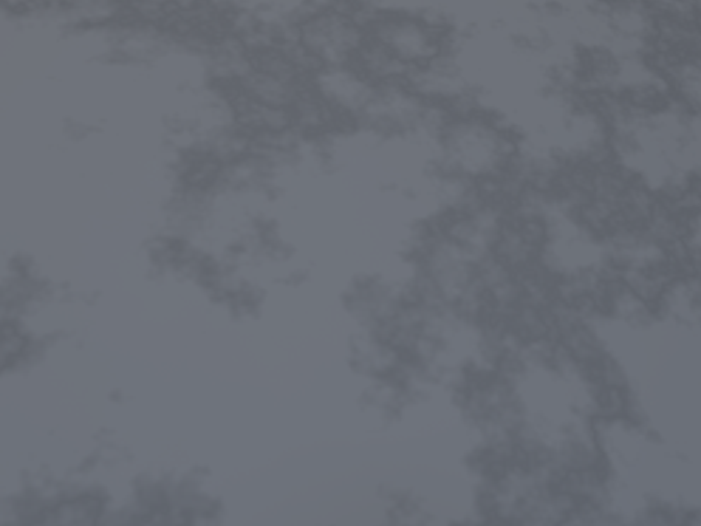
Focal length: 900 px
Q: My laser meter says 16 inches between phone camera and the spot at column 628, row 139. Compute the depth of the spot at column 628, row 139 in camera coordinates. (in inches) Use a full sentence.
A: The distance from the camera to the spot at column 628, row 139 is 16 inches.
